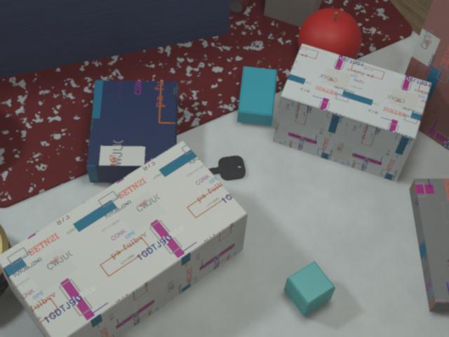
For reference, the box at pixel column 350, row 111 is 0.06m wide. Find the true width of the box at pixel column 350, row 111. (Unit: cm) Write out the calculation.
Real size = 6.0 cm (given)
No estimate is needed, so the answer is 6.0 cm.
